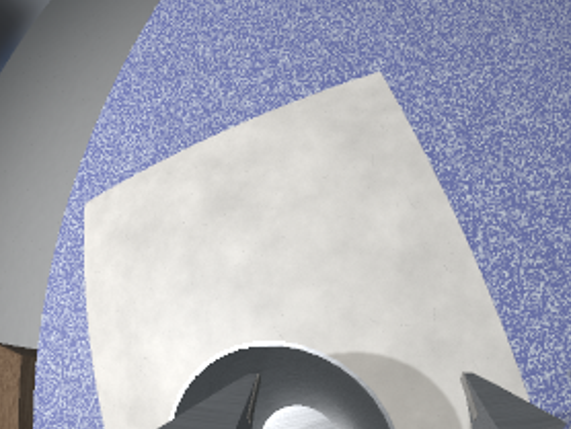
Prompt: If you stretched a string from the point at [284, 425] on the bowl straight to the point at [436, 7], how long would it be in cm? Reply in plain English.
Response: Roughly 53.7 cm.

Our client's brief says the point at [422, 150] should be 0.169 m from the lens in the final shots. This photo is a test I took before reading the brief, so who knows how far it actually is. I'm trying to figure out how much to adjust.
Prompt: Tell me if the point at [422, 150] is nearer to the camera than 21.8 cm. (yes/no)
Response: No.

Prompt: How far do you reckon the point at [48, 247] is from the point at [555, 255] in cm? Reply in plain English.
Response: That's roughly 219.9 cm.

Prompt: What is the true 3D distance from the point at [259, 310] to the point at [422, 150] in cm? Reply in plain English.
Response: 22.3 cm or so.

